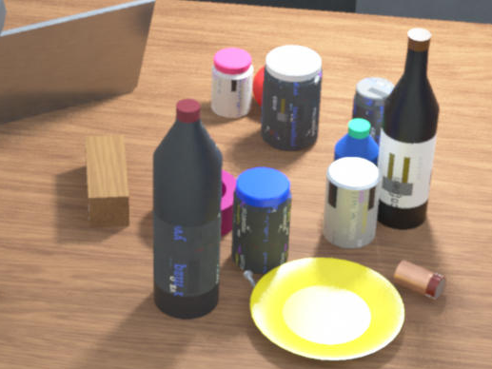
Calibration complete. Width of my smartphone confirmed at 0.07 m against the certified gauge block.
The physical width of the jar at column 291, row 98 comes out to 0.09 m.
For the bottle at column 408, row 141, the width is 0.07 m.
